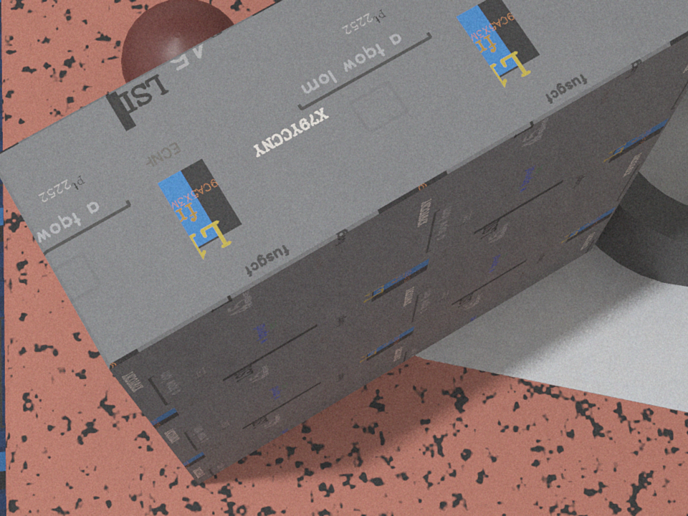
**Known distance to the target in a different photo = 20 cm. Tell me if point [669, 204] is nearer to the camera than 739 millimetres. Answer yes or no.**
Yes.

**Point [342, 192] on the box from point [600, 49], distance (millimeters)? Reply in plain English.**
The distance is about 71 millimetres.

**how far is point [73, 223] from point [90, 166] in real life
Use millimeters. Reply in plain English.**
They're about 14 millimetres apart.

